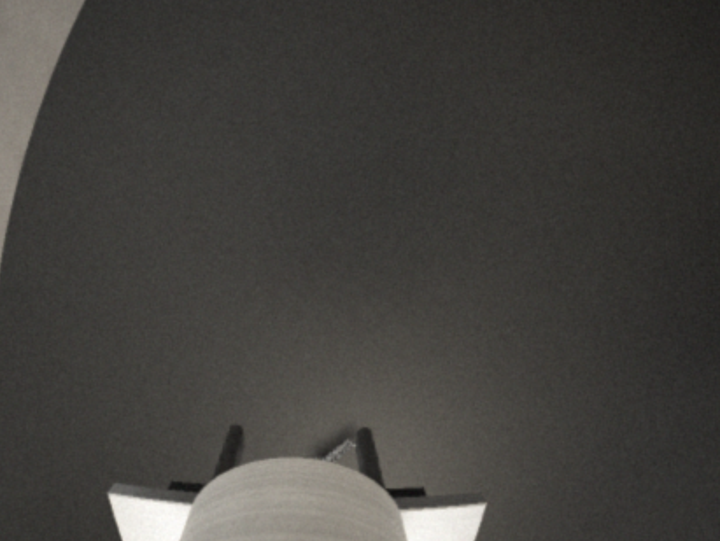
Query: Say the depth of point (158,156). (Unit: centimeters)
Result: 21.2
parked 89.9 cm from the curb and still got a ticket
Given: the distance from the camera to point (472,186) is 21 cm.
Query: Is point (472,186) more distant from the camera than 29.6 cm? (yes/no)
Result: No.
